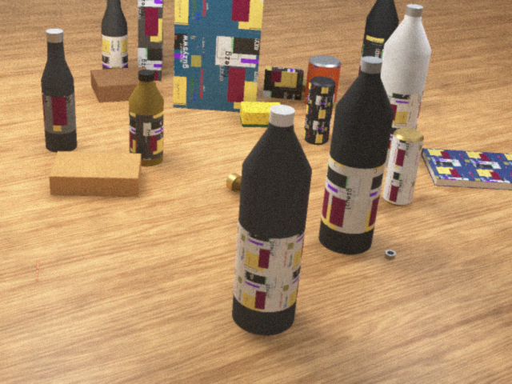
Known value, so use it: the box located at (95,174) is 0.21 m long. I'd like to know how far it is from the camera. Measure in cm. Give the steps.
Real span ≈ 21.0 cm (your figure)
Edges: (50, 173), (140, 175)
Apparent span = √((140 − 50)² + (175 − 173)²) = 90 px
Focal length ≈ 750 px
Distance = focal length × real span / apparent span = 750 × 21.0 / 90 = 175.0 cm
